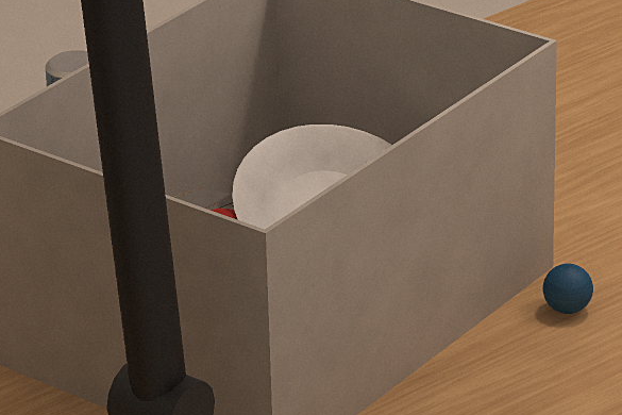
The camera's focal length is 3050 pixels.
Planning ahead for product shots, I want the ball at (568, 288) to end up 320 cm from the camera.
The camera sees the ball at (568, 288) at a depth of 258 cm.
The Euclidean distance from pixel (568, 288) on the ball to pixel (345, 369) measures 24 cm.
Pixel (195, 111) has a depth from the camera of 269 cm.
